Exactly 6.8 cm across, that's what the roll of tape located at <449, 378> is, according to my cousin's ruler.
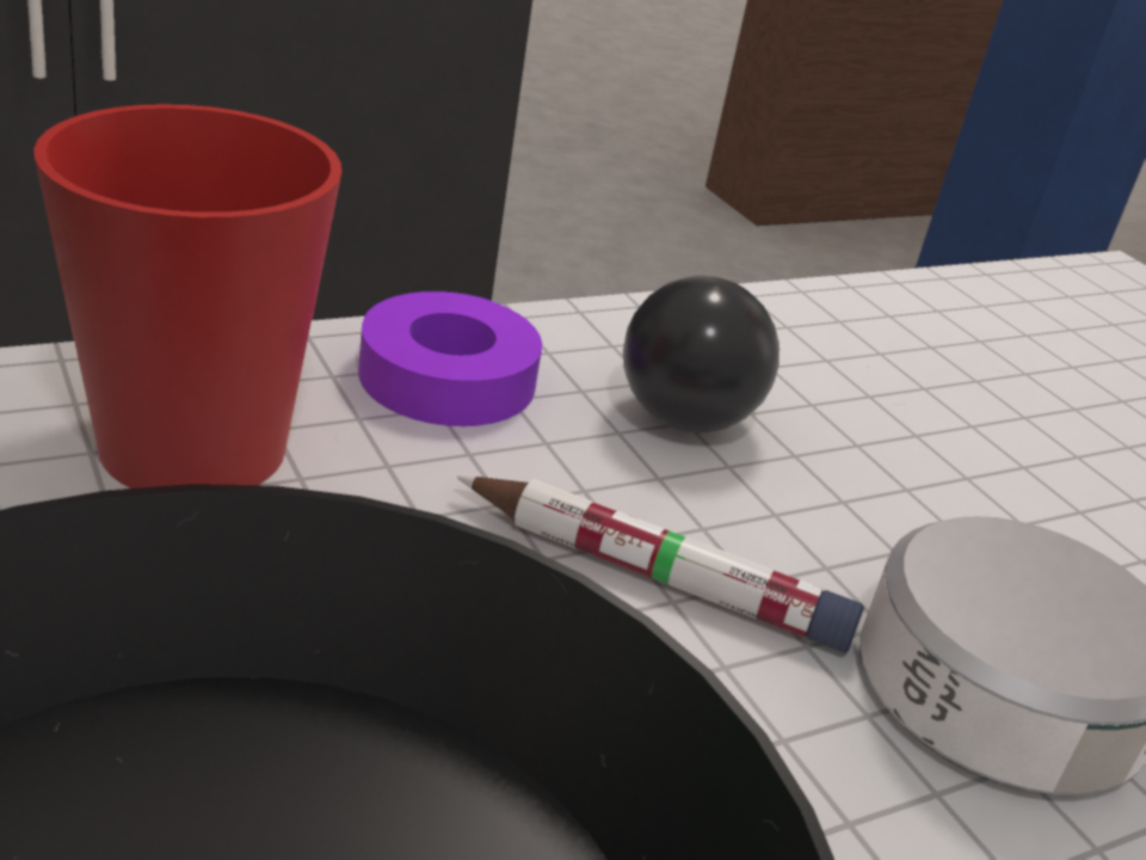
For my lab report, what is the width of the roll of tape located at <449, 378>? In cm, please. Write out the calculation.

True span = 6.8 cm (as stated)
There's nothing to calculate: the width is 6.8 cm.
